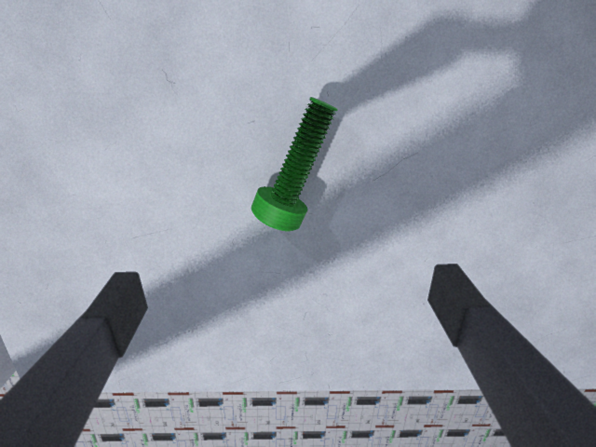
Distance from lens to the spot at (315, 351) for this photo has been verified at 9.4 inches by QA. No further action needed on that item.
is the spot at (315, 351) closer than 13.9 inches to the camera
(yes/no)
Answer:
yes
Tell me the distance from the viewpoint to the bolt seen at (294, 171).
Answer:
around 6.4 inches
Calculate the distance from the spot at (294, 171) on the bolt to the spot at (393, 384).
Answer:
around 7.3 inches
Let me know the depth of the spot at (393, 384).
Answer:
around 10.1 inches
